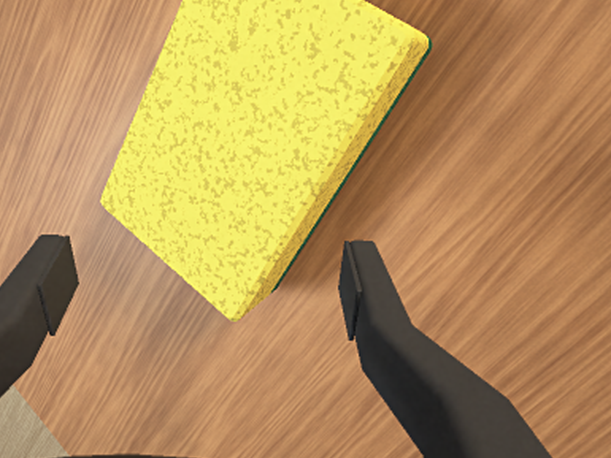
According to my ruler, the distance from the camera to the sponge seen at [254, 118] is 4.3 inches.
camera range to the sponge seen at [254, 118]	4.3 inches
